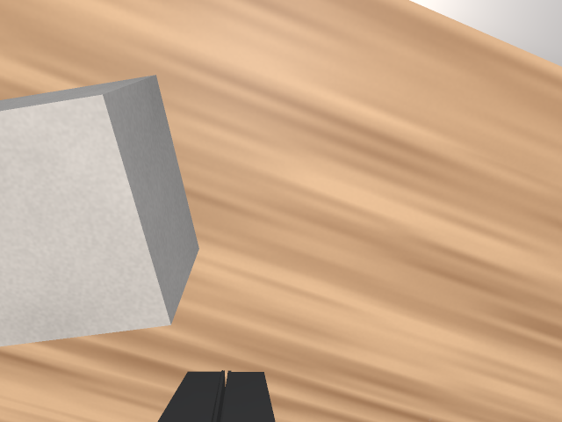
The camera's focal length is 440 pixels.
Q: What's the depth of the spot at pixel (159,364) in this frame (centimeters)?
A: About 11.7cm.
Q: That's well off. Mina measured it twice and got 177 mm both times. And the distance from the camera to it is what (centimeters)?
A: 17.7cm, going by the figure you gave.
